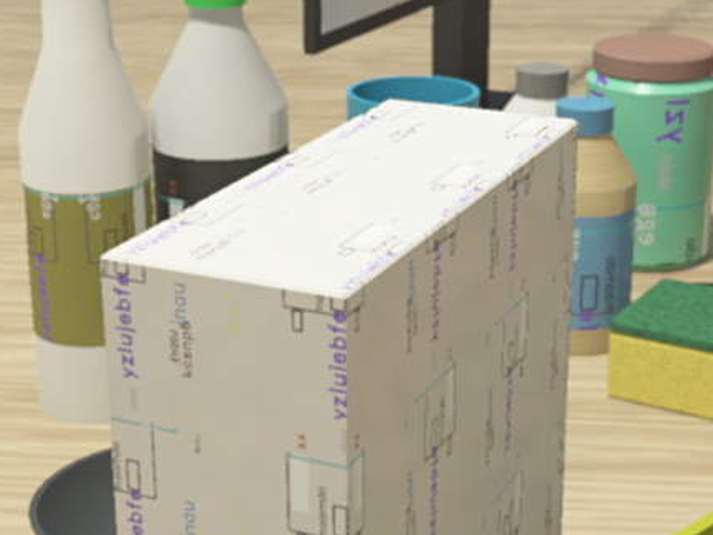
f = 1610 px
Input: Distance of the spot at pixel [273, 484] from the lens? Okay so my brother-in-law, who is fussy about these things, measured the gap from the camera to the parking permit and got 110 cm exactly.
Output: 35 cm
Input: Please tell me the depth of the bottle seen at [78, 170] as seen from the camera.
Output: 72.6 cm
